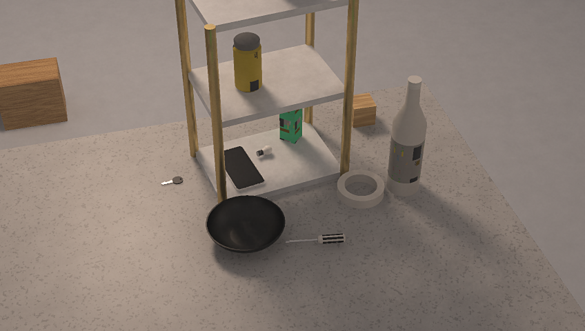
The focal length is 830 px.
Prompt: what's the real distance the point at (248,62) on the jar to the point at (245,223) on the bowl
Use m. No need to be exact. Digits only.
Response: 0.4

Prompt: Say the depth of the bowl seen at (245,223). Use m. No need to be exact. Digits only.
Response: 1.8

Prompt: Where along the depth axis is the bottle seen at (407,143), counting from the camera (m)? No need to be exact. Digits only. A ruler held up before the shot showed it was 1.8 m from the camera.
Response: 1.8

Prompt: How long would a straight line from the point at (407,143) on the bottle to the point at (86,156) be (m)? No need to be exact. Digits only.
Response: 0.8

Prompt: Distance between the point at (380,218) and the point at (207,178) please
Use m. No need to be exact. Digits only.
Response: 0.4

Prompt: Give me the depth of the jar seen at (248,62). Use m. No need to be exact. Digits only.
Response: 1.7

